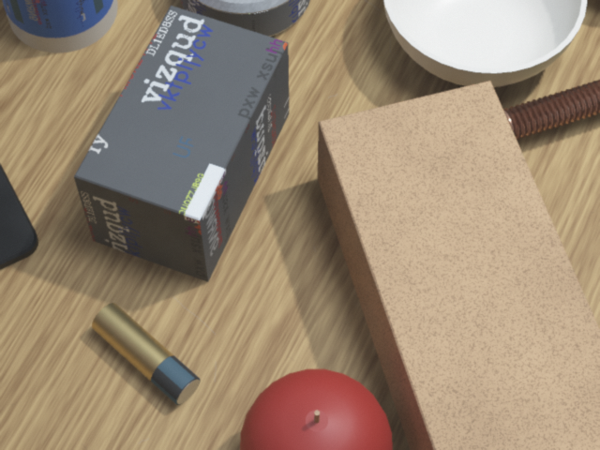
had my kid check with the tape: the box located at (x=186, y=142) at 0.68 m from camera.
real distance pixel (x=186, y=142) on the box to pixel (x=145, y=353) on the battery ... 0.116 m.
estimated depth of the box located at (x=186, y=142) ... 0.68 m.
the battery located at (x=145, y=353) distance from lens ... 0.678 m.
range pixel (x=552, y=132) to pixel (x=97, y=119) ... 0.28 m.
